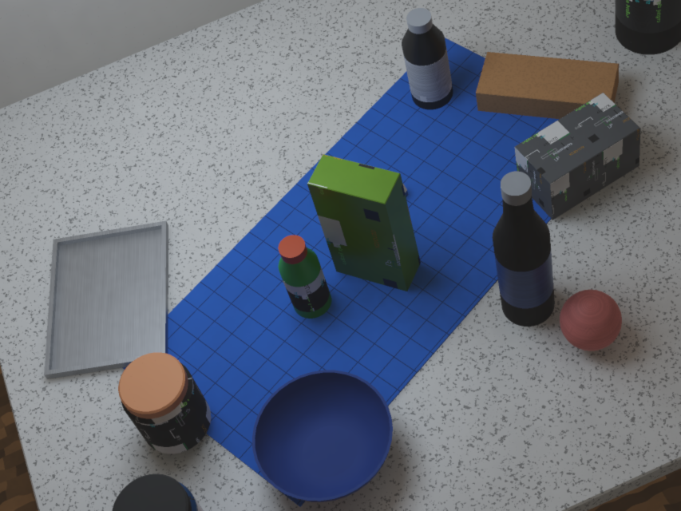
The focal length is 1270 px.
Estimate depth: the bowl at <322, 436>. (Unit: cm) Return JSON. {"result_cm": 138}
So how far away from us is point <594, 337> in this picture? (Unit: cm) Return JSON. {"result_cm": 134}
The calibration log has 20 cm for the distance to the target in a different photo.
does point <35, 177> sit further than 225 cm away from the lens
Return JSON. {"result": false}
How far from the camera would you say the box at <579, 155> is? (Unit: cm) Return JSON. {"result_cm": 144}
